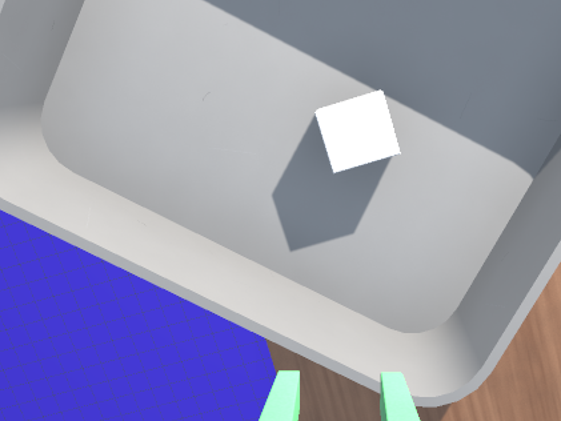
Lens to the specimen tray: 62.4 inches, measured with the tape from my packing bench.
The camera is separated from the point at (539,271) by 11.3 inches.
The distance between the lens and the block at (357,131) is 12.9 inches.
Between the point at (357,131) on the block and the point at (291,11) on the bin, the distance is 3 inches.
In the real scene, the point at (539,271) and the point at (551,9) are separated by 5.6 inches, point to point.
